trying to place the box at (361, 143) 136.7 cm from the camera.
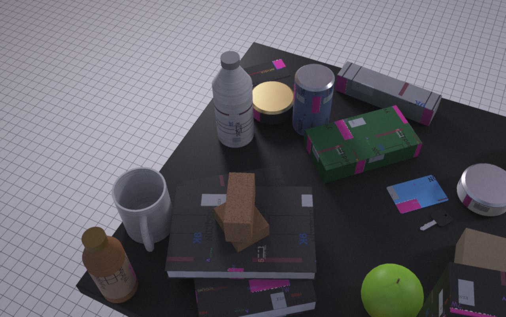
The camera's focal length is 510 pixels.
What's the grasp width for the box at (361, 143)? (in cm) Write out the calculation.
Distance ≈ 88.3 cm
Endpoints: (355, 116), (370, 169)
Size in pixels = √((370 - 355)² + (169 - 116)²) = 55 px
True size = distance · size in pixels / focal length = 88.3 · 55 / 510 = 9.5 cm
